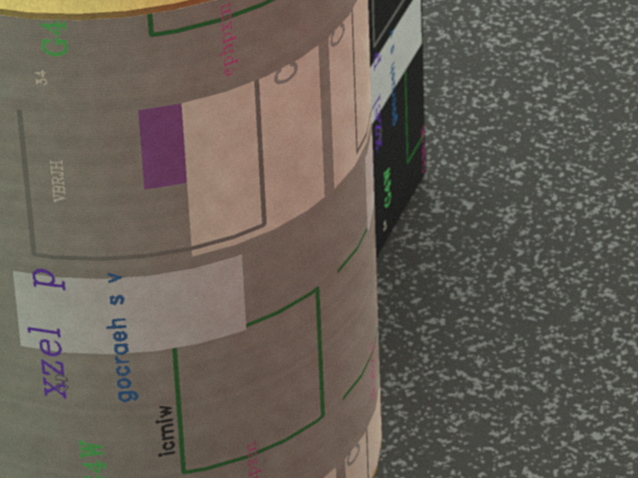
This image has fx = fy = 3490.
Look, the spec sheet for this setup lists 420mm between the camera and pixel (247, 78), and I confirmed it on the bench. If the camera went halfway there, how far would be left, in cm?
21 cm
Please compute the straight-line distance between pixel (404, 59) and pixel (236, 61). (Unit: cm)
32.9 cm
